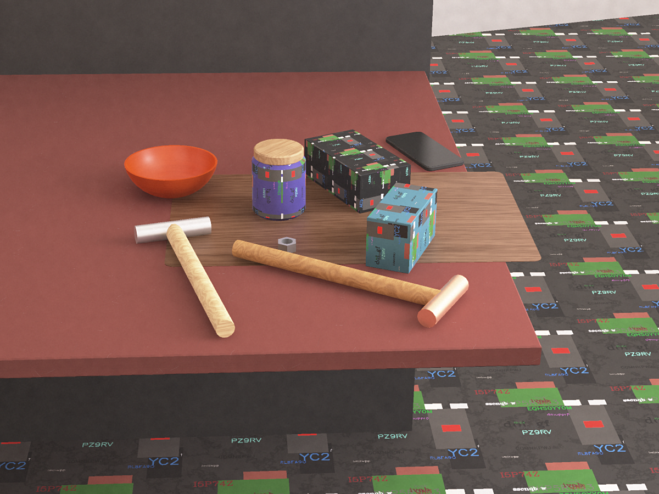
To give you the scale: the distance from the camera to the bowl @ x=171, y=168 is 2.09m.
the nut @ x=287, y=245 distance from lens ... 1.85m
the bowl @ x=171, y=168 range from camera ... 2.09m
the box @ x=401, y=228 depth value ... 1.77m
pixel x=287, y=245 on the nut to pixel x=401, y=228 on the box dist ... 0.18m
